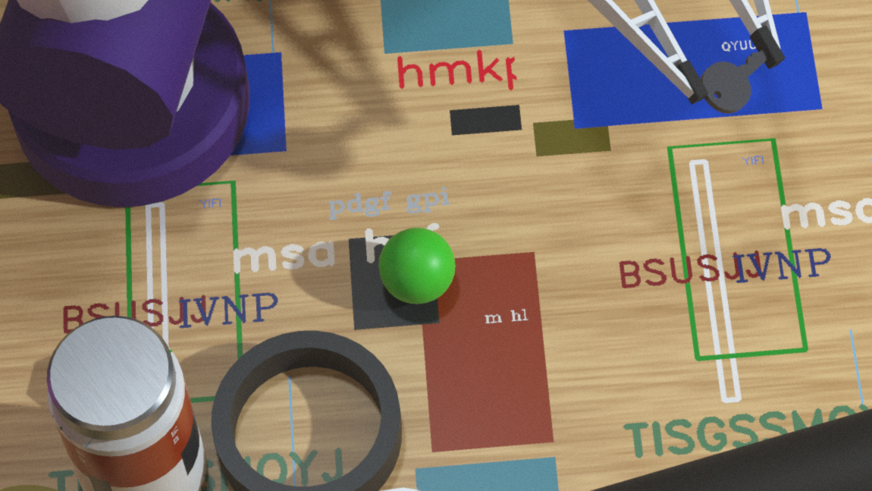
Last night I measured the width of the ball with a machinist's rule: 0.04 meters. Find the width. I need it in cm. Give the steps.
Real size = 4.0 cm, as given
Answer: 4.0 cm
